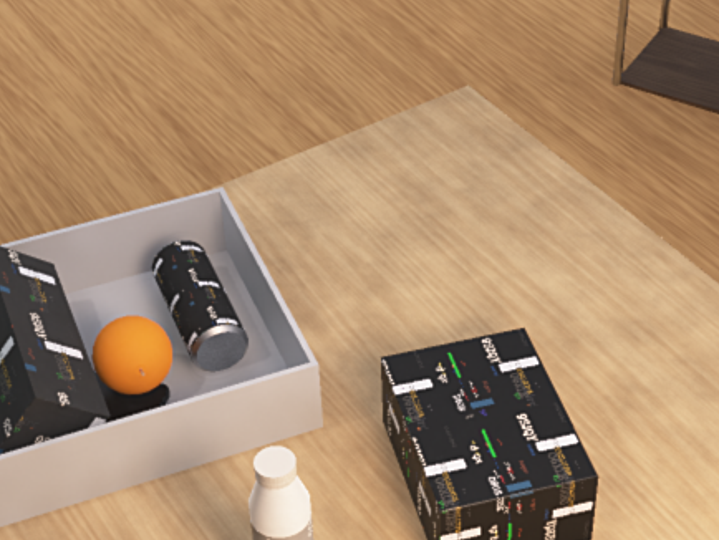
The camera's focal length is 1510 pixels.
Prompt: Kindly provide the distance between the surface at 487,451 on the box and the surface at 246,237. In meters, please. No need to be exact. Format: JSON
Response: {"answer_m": 0.34}

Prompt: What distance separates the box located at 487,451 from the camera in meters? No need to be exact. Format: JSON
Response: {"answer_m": 1.16}

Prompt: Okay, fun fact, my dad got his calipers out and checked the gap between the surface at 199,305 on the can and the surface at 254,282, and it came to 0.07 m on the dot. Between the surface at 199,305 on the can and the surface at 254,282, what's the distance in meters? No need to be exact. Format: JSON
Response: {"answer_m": 0.07}

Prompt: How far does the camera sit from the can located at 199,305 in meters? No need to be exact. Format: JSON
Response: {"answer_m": 1.33}

